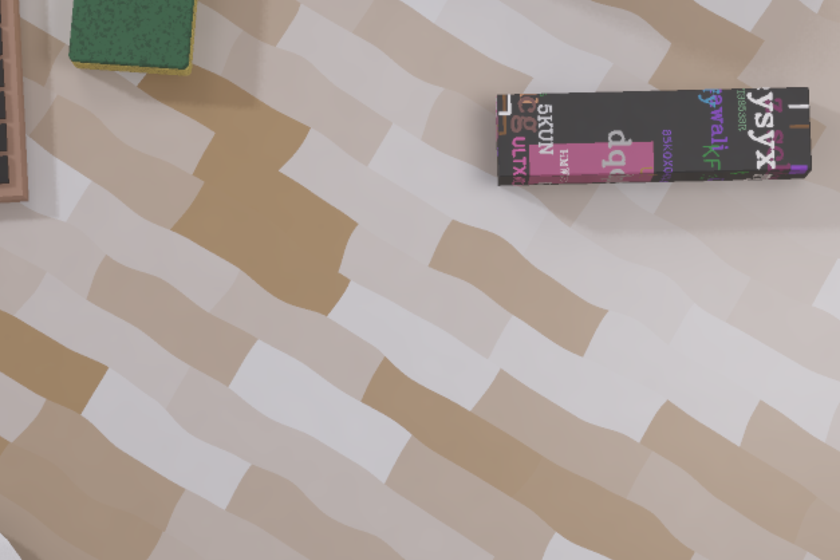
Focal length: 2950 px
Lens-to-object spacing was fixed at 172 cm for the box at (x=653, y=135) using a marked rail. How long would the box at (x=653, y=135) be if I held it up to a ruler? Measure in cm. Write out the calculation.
Depth ≈ 172.0 cm (from the question)
Endpoints: (497, 140), (809, 132)
Span in the image = √((809 − 497)² + (140 − 132)²) = 312 px
Physical span = depth × span in the image ÷ focal length = 172.0 × 312 ÷ 2950 = 18.2 cm
